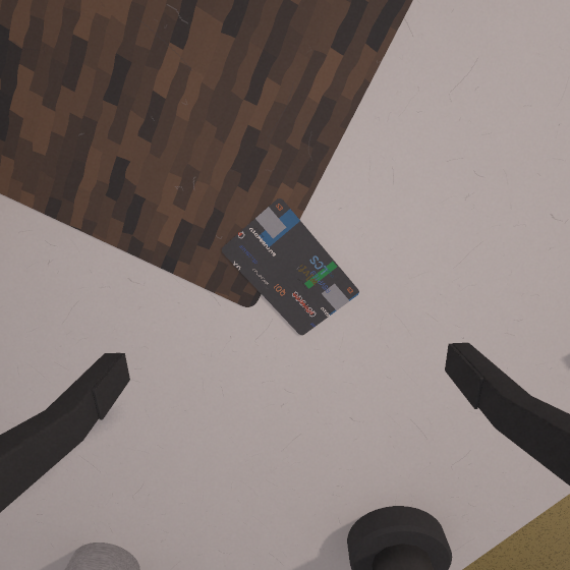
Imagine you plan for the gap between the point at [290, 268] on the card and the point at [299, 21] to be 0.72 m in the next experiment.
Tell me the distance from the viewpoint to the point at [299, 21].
0.19 m.
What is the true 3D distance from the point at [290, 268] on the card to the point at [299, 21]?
0.14 m.
